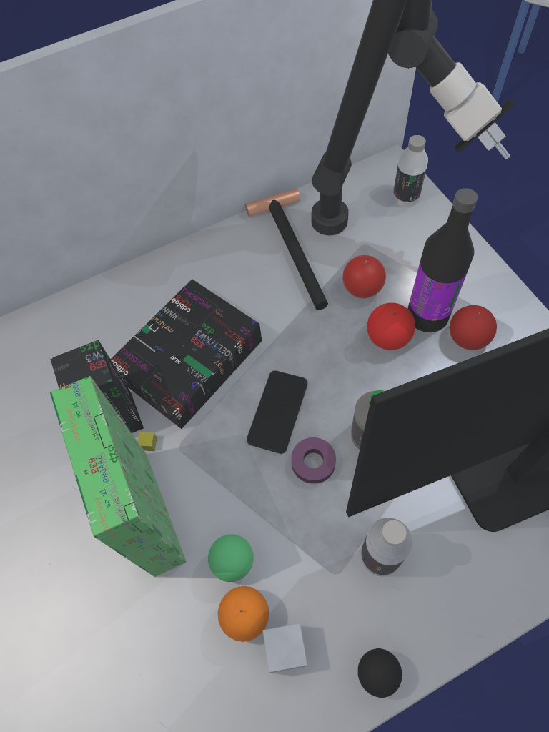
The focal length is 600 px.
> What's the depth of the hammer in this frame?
approximately 115.3 cm
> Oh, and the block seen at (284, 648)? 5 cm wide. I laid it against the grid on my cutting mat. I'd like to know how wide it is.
5 cm
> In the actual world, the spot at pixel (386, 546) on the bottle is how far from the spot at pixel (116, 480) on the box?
approximately 35.5 cm
